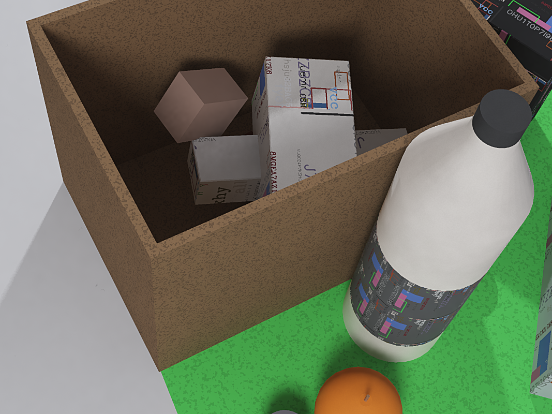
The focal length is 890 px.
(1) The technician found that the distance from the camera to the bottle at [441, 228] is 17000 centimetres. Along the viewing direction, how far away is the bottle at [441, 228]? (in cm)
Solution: Roughly 55 centimetres. The 17000 centimetres figure must have the wrong number or unit.
